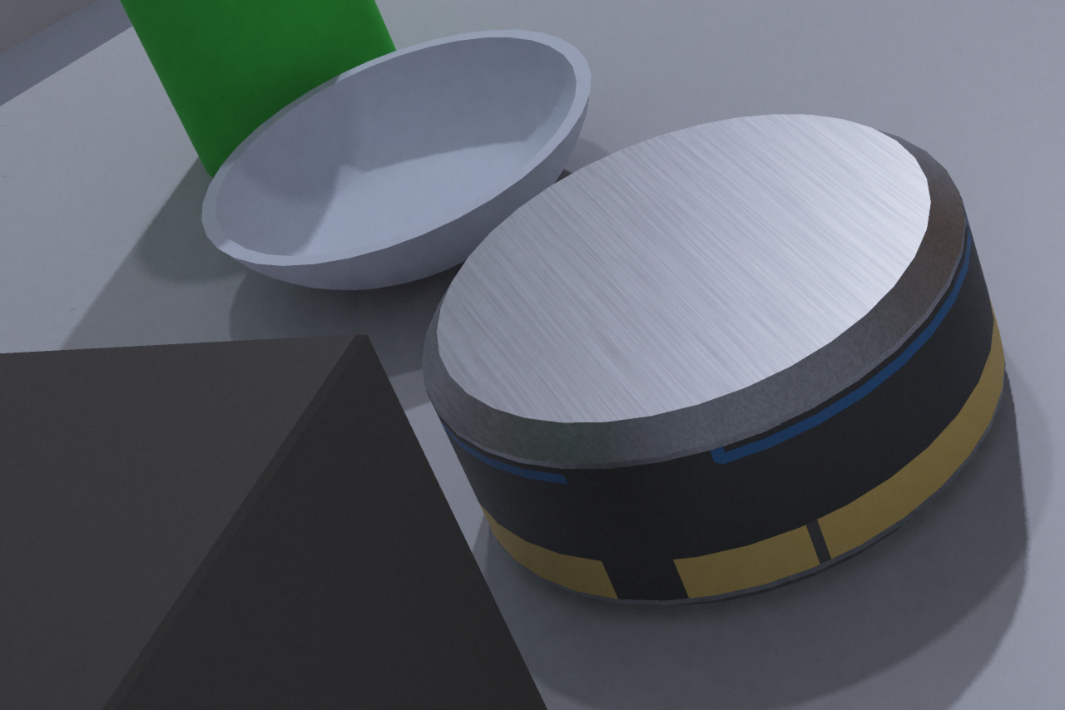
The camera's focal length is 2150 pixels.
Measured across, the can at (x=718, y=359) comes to 81 mm.
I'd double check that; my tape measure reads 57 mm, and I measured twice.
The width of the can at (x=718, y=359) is 57 mm.
